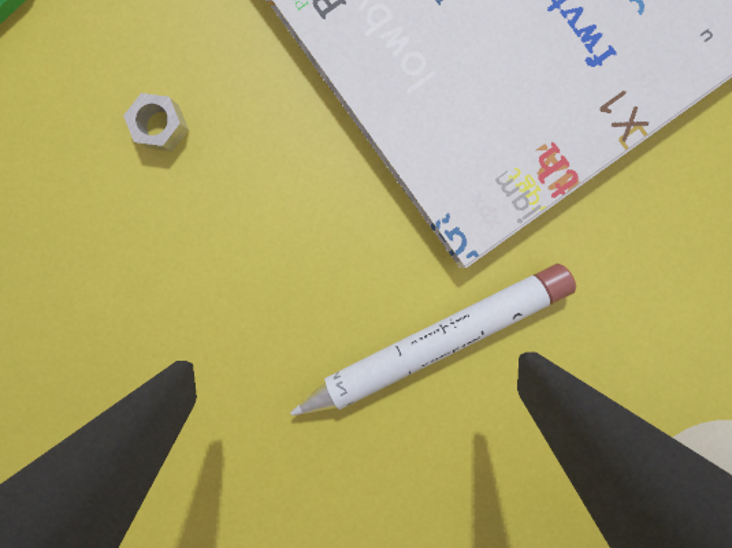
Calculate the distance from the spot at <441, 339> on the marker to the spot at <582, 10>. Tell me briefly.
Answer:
Looks like 0.114 metres.
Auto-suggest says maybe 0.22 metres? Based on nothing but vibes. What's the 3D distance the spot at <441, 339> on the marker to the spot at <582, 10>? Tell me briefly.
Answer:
0.114 metres
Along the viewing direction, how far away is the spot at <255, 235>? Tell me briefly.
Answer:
Looks like 0.162 metres.
